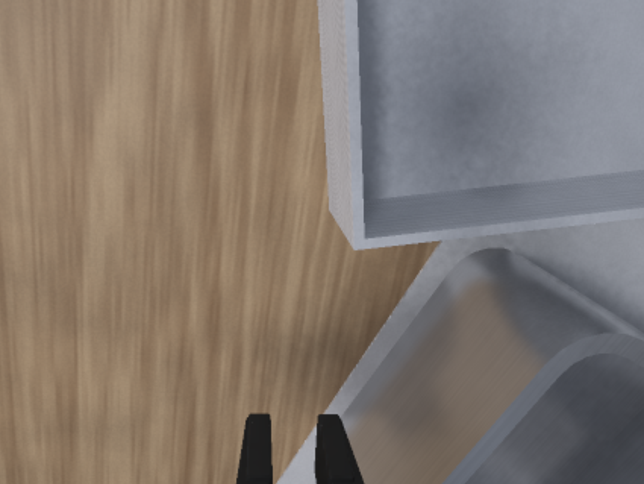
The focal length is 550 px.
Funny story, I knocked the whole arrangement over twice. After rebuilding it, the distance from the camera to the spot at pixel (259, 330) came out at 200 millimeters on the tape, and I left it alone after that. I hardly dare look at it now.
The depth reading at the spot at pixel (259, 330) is 200 millimeters.
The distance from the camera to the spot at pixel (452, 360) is 174 millimeters.
